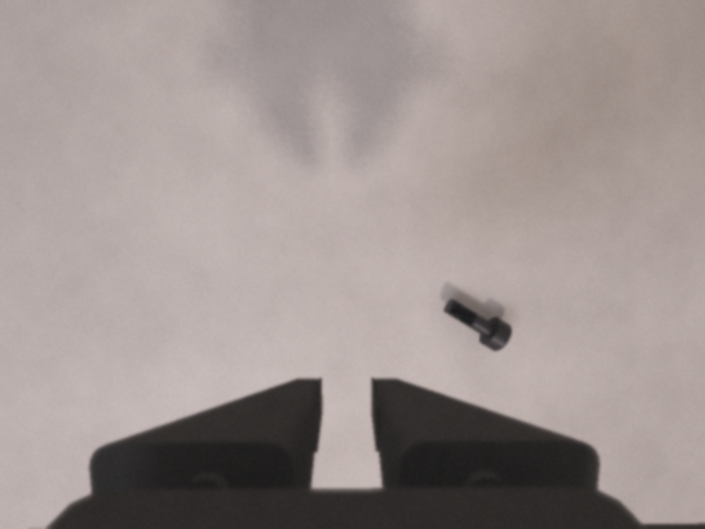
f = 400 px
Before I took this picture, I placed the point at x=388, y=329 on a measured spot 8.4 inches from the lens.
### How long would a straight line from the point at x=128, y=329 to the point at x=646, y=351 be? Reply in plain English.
A straight line from the point at x=128, y=329 to the point at x=646, y=351 would be 11.1 inches long.

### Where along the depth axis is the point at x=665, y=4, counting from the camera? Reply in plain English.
The range from the camera to the point at x=665, y=4 is 7.9 inches.

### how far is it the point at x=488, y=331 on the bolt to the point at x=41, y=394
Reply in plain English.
The 3D distance between the point at x=488, y=331 on the bolt and the point at x=41, y=394 comes to 9.3 inches.

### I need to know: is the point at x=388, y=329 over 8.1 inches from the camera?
Yep.

